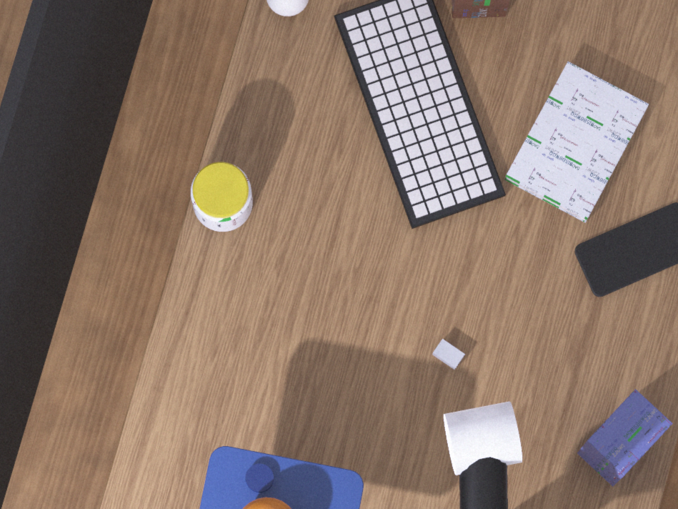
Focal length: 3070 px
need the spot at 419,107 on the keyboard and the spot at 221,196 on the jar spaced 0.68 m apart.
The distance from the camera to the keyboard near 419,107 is 4.01 m.
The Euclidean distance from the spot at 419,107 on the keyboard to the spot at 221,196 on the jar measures 0.3 m.
